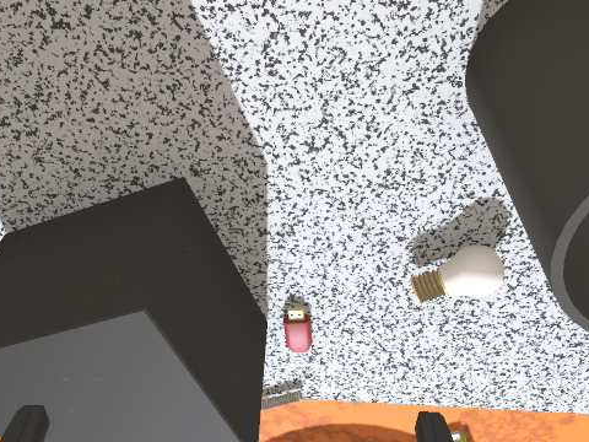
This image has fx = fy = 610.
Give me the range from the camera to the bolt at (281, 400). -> 35.1 cm
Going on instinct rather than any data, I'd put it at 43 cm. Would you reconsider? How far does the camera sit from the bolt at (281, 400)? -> 35.1 cm
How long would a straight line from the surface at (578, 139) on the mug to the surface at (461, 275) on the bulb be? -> 12.9 cm
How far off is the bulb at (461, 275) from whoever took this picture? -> 27.2 cm
